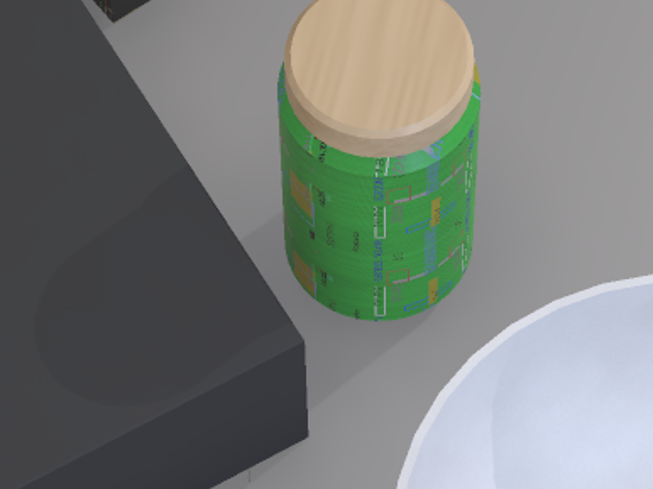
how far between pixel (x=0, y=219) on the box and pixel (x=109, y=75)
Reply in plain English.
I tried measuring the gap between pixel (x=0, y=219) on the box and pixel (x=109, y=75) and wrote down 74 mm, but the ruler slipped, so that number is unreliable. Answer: It comes to 63 mm.
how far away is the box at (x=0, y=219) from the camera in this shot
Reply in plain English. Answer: Close to 1036 mm.
